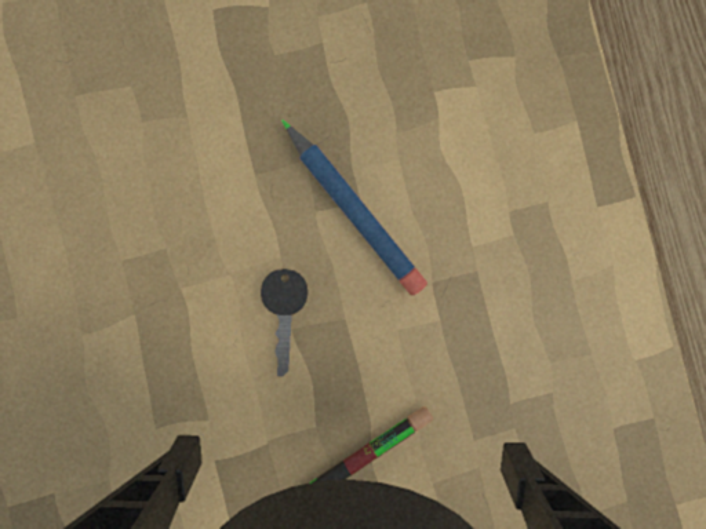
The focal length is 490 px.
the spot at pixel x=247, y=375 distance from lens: 249 mm
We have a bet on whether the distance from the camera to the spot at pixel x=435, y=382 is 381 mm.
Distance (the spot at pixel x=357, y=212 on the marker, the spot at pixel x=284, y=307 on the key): 61 mm
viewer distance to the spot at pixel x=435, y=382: 259 mm
